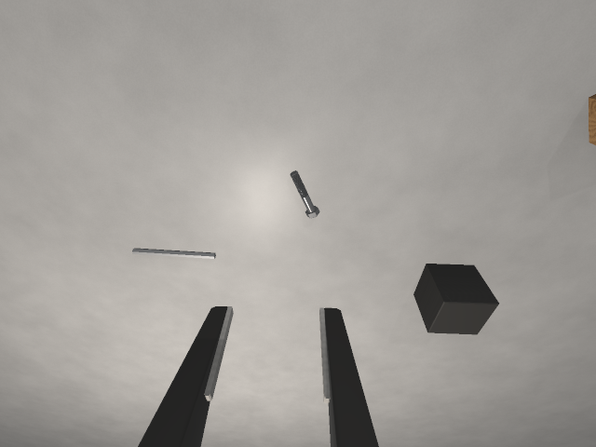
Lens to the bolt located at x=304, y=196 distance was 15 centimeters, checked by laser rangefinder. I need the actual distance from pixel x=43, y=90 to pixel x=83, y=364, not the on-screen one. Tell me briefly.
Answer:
Pixel x=43, y=90 and pixel x=83, y=364 are 27.3 centimeters apart.
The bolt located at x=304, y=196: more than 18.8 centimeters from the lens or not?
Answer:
No
